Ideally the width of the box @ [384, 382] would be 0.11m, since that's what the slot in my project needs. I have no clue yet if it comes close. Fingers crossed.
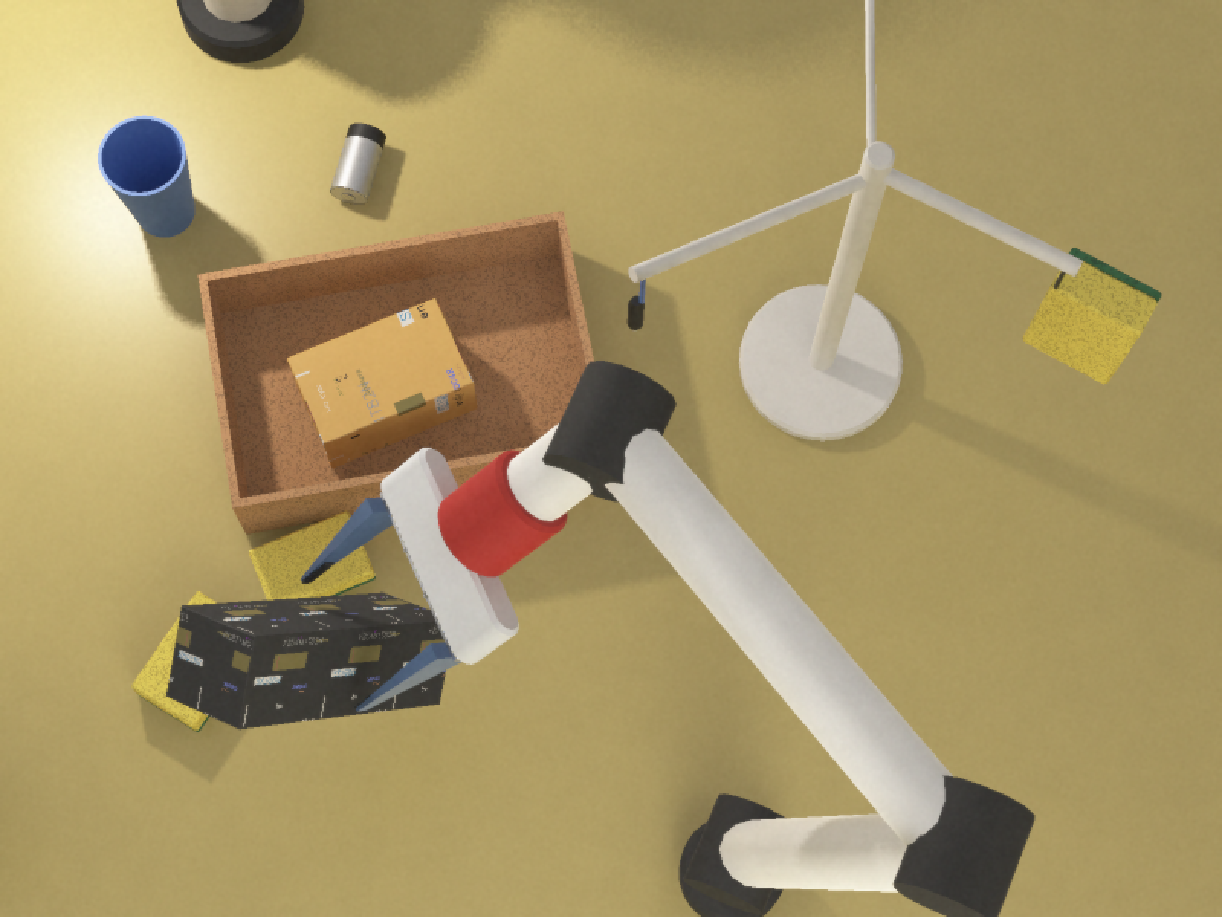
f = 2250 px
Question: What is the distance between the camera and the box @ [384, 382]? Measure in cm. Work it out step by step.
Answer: True span ≈ 13.0 cm
Edge pixels: (308, 413), (459, 351)
Apparent span = √((459 - 308)² + (413 - 351)²) = 163 px
Depth = focal length · true span / apparent span = 2250 · 13.0 / 163 = 179.4 cm
